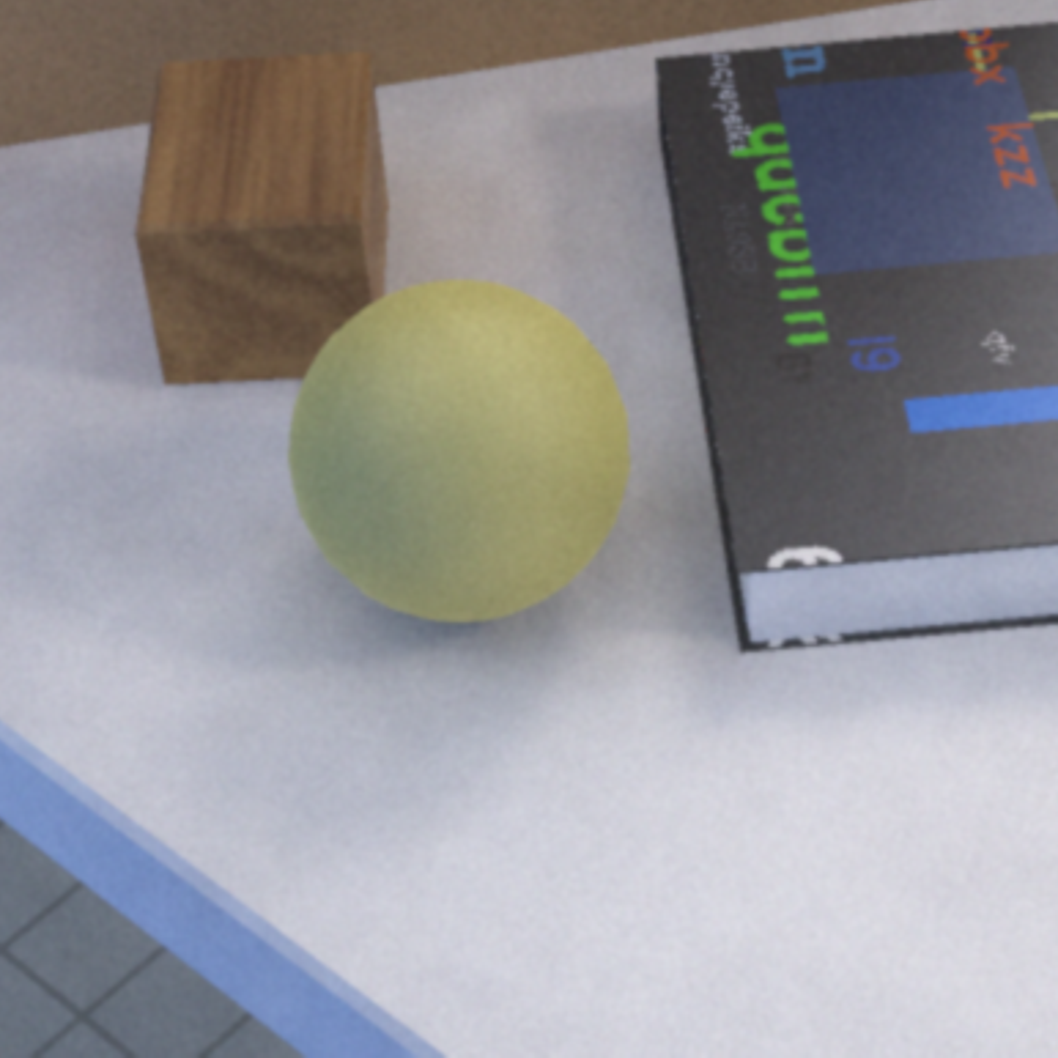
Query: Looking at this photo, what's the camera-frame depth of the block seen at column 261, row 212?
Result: ~542 mm
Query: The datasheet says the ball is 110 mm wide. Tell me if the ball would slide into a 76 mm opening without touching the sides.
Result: no
